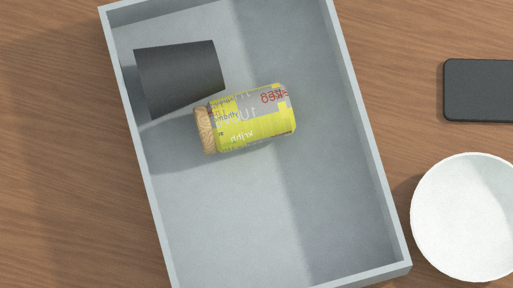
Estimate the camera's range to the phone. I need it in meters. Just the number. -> 1.94
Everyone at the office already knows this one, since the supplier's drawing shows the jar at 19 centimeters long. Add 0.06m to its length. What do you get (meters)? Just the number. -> 0.25
